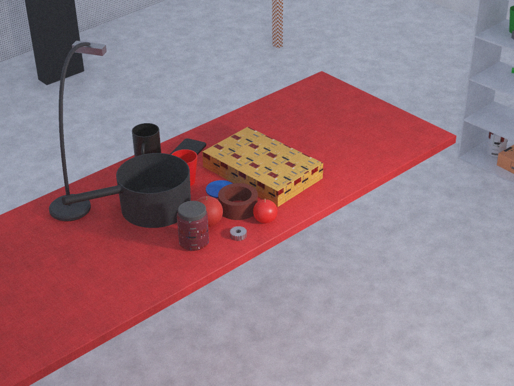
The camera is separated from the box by 263 cm.
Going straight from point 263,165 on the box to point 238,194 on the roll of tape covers 12 cm.
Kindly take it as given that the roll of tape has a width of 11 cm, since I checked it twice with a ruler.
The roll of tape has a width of 11 cm.
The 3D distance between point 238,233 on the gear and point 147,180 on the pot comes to 37 cm.
